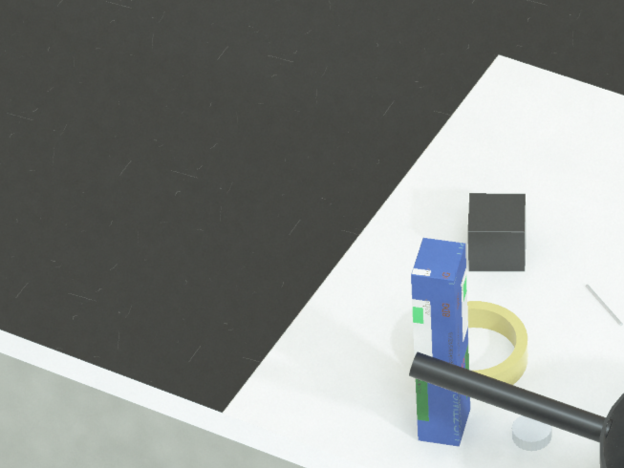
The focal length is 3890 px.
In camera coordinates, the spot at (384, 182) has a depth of 15 ft.
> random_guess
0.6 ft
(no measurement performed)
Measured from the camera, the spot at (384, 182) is 15 ft away.
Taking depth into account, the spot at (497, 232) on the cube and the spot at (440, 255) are 0.8 ft apart.
